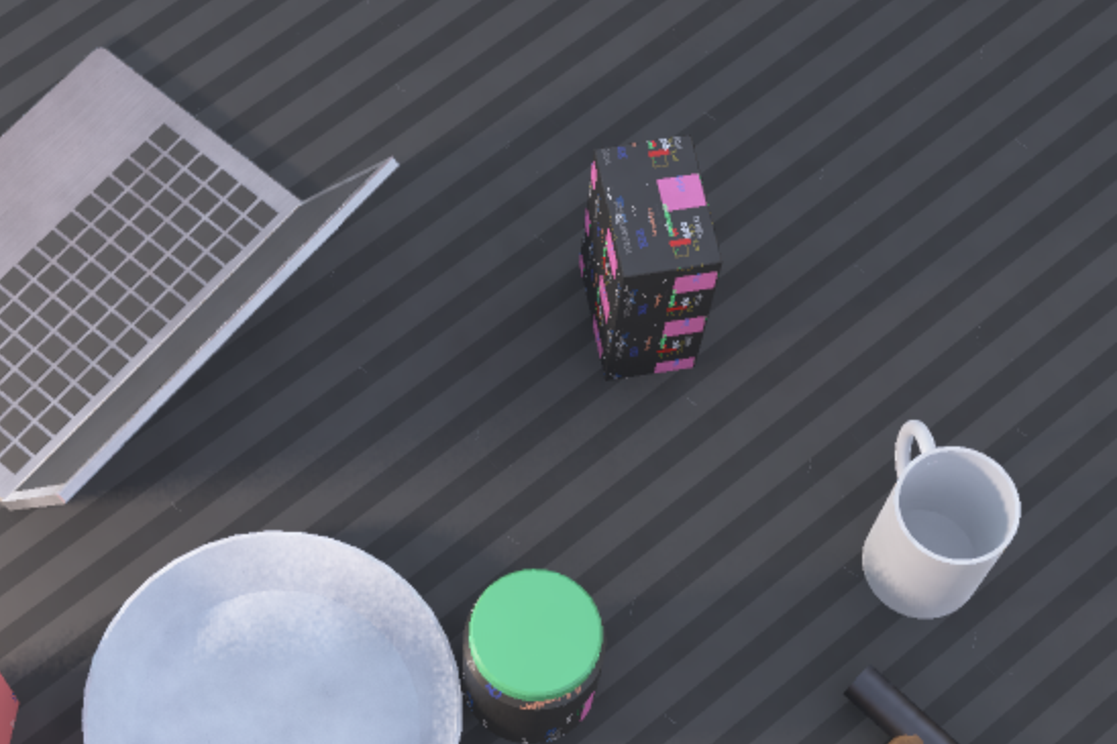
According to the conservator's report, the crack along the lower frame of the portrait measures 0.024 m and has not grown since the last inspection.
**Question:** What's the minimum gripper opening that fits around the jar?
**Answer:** It's about 0.09 m across.

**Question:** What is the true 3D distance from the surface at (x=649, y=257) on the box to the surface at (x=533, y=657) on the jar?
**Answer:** It's about 0.26 m.

